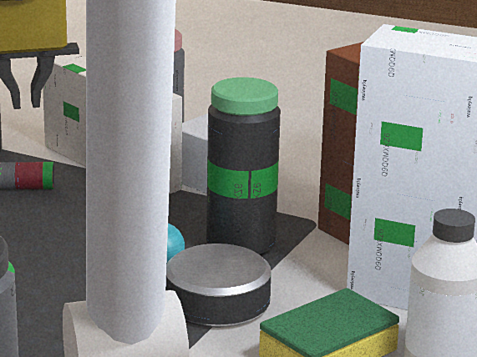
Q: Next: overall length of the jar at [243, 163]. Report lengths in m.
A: 0.144 m.
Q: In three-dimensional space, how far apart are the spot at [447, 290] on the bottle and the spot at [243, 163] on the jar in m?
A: About 0.236 m.
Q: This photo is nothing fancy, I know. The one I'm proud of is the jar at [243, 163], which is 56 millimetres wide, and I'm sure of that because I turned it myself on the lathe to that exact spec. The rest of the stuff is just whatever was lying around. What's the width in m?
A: 0.056 m wide.
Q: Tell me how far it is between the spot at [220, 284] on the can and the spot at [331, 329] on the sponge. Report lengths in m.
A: 0.094 m
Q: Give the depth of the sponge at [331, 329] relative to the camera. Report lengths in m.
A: Depth: 0.951 m.
